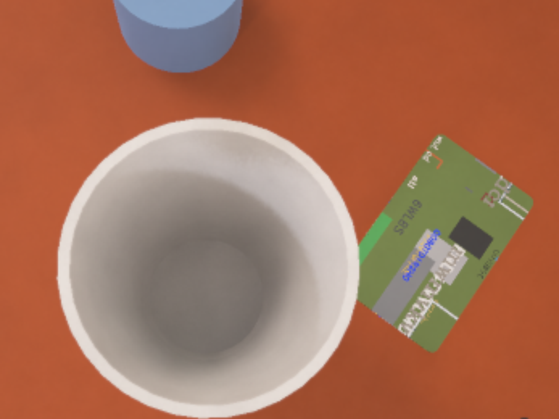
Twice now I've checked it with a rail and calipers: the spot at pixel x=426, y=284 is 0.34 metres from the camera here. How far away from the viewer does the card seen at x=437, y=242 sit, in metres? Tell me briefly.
Depth: 0.346 metres.
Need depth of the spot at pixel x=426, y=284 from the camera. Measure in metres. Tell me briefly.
No need to estimate: it's 0.34 metres.
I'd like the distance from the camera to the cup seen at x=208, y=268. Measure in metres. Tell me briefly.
It's 0.324 metres away.
